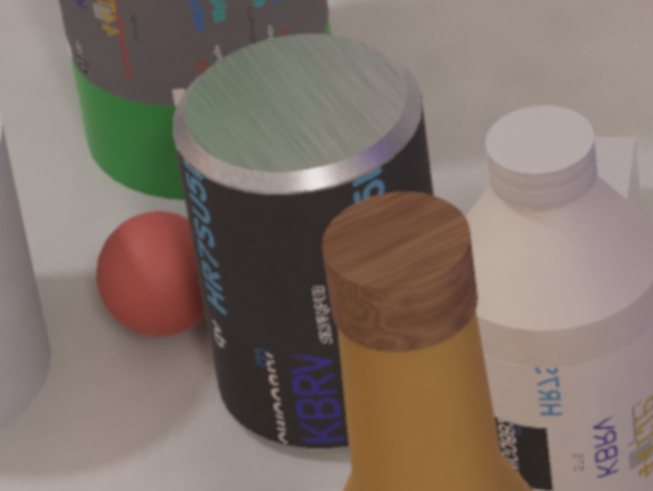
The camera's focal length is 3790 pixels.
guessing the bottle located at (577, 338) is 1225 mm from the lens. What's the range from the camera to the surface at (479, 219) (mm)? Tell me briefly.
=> About 1055 mm from the camera.
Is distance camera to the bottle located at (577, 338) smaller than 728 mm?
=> nope
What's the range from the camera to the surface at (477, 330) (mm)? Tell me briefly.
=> I'd say 773 mm.
